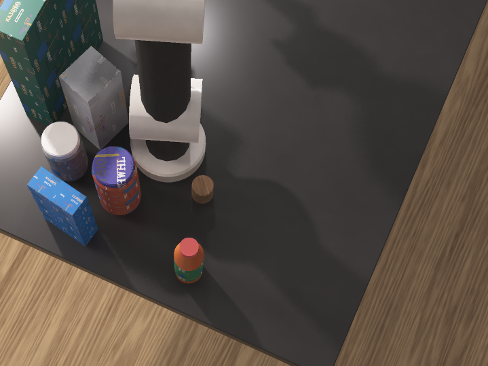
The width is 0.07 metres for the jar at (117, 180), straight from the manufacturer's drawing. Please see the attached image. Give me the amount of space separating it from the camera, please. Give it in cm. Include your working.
Real span = 7.0 cm (given)
Endpoints: (95, 187), (137, 174)
Apparent span = √((137 − 95)² + (187 − 174)²) = 44 px
Focal length ≈ 850 px
Depth = focal length × real span / apparent span = 850 × 7.0 / 44 = 135.2 cm
